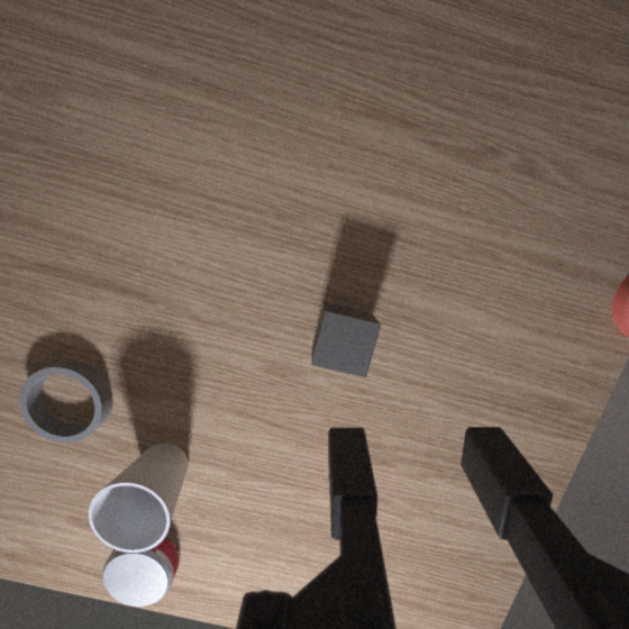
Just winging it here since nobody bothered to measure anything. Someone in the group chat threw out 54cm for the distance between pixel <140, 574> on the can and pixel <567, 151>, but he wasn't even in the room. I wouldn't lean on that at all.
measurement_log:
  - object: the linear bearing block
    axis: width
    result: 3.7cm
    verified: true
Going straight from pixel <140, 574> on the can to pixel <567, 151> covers 68.6cm.
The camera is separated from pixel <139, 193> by 38.3cm.
